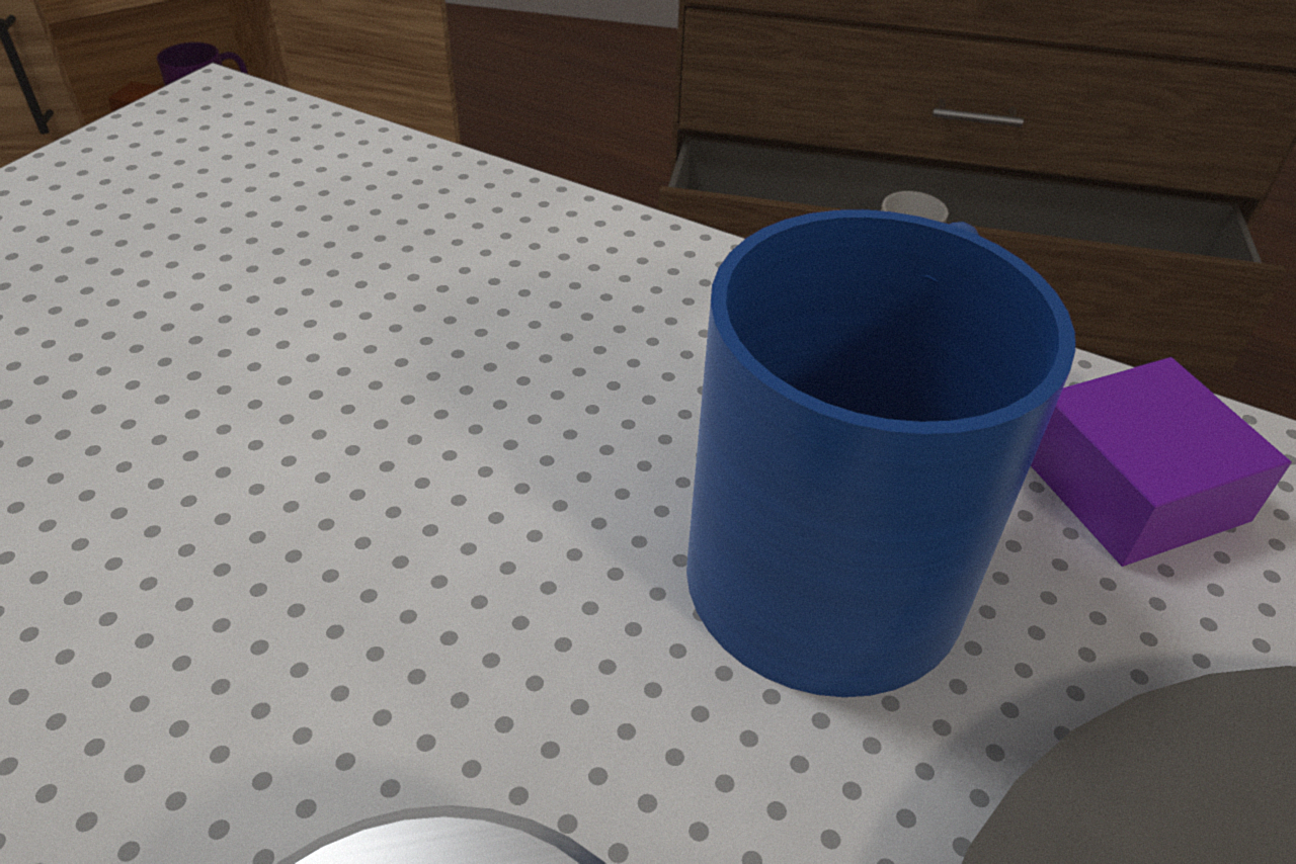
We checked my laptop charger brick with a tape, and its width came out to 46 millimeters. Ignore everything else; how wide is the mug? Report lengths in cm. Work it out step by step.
Depth ≈ 20.6 cm
Edges: (697, 439), (1029, 469)
Size in the image = √((1029 - 697)² + (469 - 439)²) = 333 px
Focal length ≈ 1030 px
True size = depth × size in the image / focal length = 20.6 × 333 / 1030 = 6.7 cm
